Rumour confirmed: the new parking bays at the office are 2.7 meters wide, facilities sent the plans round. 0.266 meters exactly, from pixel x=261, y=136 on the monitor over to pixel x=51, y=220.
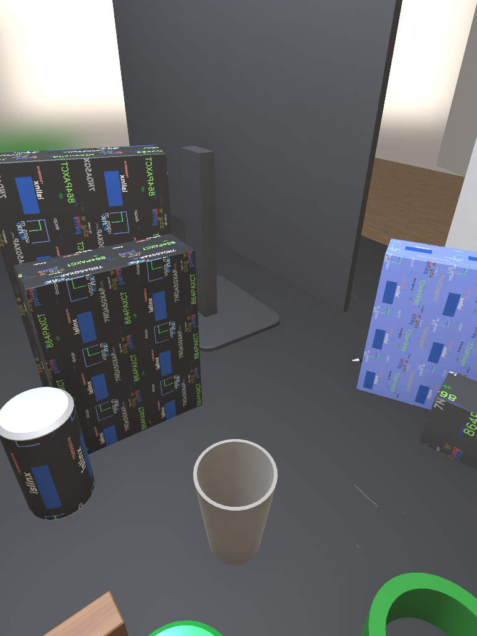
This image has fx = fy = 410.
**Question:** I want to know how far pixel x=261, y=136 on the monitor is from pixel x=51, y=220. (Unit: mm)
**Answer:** 266 millimetres

